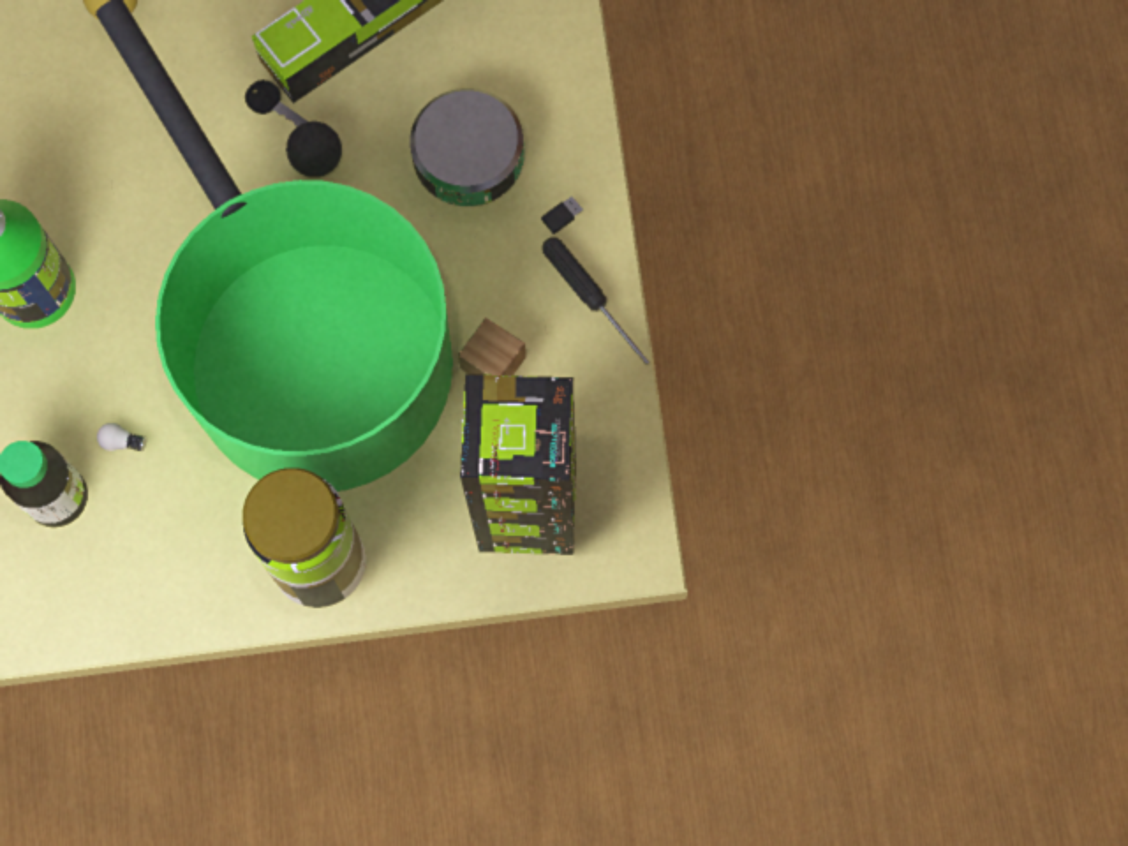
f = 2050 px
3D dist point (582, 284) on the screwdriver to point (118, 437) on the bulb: 0.36 meters
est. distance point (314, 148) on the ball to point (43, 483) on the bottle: 0.32 meters
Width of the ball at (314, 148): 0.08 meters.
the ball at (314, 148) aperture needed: 0.08 meters
